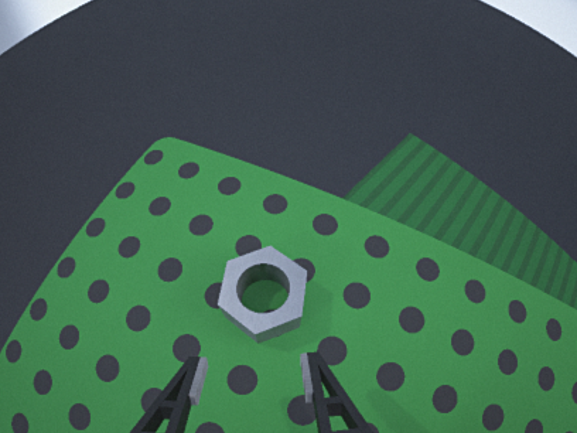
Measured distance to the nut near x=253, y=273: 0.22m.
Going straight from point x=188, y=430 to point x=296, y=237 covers 0.157m.
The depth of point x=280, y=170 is 1.819m.
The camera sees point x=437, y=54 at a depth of 2.69m.
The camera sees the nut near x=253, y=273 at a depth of 0.22m.
